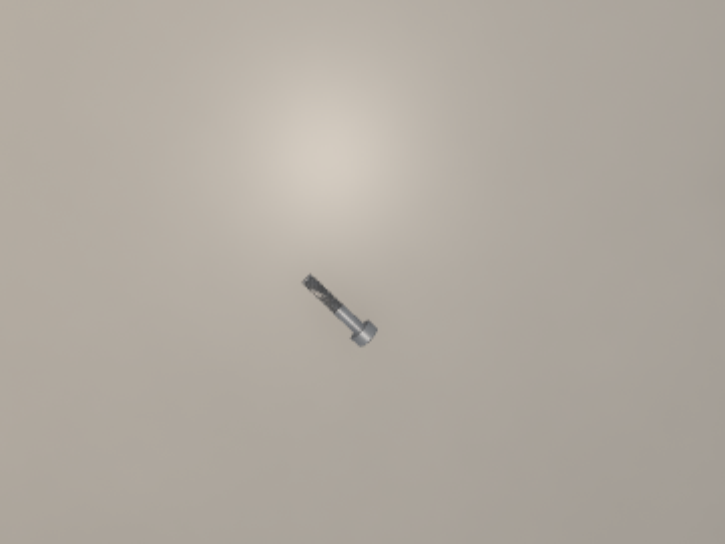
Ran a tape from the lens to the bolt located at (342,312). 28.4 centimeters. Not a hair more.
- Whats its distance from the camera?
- 28.4 centimeters.
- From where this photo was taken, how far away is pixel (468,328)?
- Approximately 29.4 centimeters.
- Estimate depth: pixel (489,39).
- Approximately 27.6 centimeters.
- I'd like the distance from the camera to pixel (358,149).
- Approximately 28.1 centimeters.
